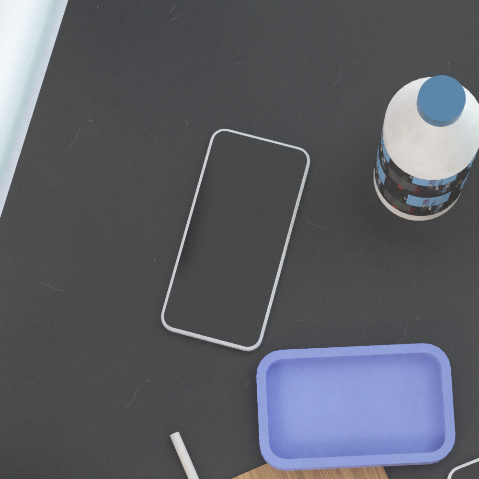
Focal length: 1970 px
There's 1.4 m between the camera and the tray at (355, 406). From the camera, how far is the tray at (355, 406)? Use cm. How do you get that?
Depth = 140.0 cm, as given
No estimate is needed, so the answer is 140.0 cm.
